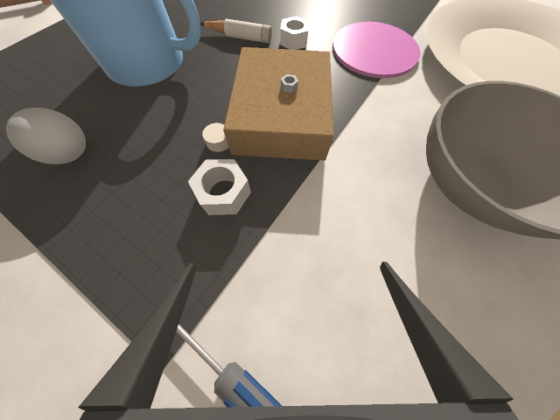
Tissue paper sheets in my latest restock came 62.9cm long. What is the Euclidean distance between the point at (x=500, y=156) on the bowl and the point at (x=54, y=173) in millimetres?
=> Approx. 393 millimetres
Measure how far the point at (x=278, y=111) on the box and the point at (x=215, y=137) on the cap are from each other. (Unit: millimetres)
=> Approx. 59 millimetres
